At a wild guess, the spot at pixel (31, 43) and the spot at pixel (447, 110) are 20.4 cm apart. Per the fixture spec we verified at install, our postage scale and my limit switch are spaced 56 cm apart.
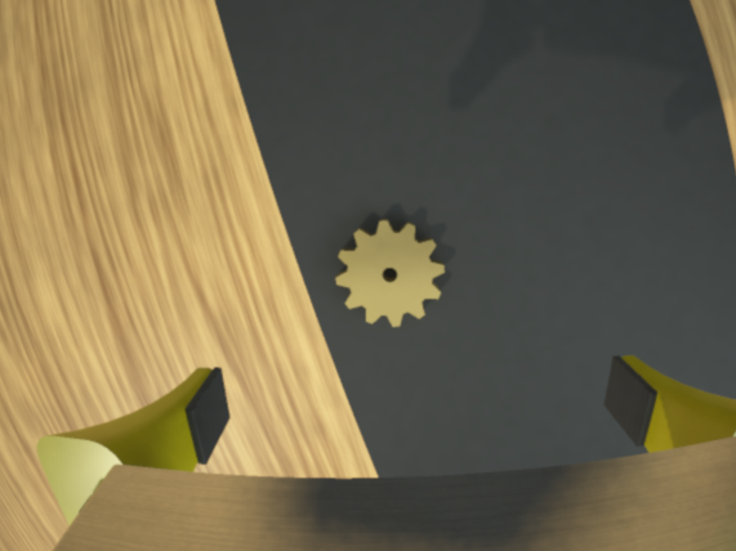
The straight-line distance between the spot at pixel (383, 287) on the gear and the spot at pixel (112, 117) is 17.7 cm.
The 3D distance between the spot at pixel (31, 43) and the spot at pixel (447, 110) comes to 25.8 cm.
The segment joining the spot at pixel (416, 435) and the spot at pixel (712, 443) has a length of 20.5 cm.
